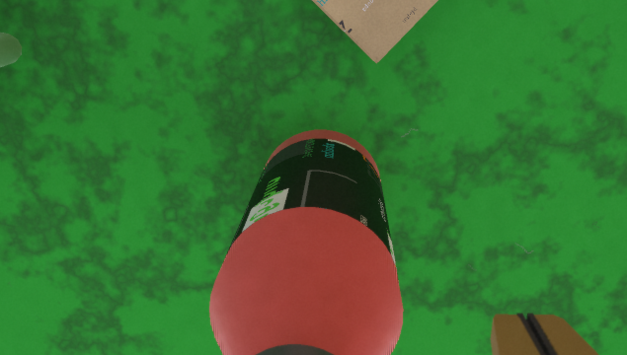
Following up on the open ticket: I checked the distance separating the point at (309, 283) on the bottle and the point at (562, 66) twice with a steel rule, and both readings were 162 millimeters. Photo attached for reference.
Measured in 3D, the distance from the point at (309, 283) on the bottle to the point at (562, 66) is 162 millimeters.
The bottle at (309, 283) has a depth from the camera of 136 millimeters.
